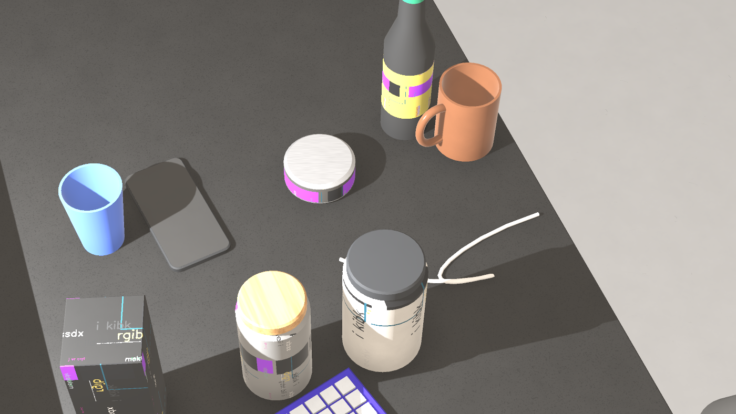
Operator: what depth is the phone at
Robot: 1.43 meters
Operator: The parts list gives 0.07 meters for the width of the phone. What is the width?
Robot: 0.07 meters
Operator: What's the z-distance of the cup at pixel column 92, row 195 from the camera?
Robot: 1.32 meters
